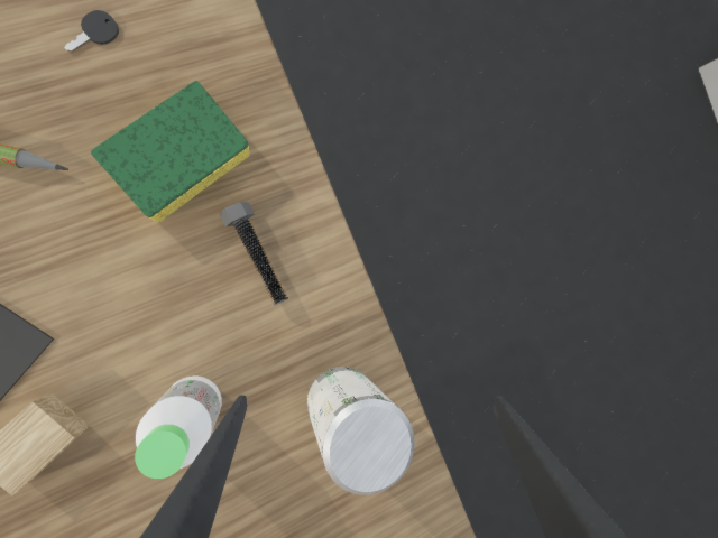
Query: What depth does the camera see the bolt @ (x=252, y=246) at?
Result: The distance between the lens and the bolt @ (x=252, y=246) is 14.4 inches.
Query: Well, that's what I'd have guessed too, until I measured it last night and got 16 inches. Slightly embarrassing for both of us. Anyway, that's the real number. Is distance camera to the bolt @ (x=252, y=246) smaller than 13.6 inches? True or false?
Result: false
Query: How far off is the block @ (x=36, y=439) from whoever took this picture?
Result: Along the camera's viewing axis, the block @ (x=36, y=439) is 13.8 inches out.
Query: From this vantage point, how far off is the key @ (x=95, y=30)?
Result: Relative to the camera, the key @ (x=95, y=30) sits at a depth of 15.6 inches.
